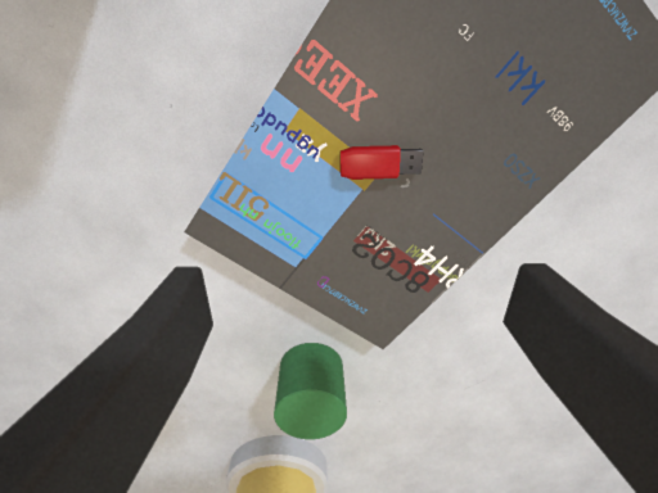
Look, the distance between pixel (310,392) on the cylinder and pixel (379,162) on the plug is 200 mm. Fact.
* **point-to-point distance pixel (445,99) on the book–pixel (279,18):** 122 mm
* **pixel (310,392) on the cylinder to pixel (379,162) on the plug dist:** 200 mm
